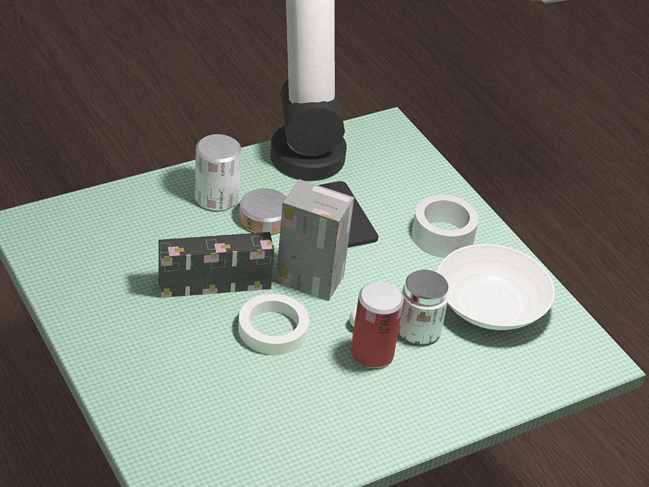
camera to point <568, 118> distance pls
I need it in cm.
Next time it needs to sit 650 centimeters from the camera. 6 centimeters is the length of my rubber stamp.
372 centimeters
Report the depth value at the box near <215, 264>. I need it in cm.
207 centimeters
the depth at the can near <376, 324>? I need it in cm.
196 centimeters
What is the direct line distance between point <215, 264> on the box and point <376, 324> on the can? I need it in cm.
28 centimeters
